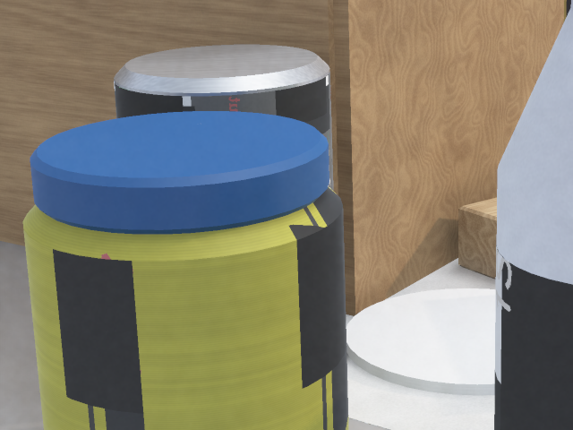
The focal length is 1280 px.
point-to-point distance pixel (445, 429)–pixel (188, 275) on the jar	5 inches
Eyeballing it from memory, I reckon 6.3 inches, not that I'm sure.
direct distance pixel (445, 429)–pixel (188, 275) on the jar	5 inches
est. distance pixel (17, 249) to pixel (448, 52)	8.8 inches
